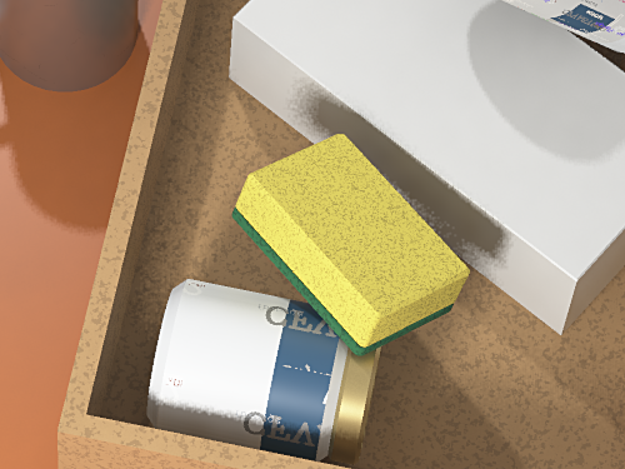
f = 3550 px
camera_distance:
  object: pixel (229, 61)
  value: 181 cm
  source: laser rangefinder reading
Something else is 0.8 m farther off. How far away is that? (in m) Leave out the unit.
2.61

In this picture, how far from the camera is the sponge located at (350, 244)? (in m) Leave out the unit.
1.67

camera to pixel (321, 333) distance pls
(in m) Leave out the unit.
1.67

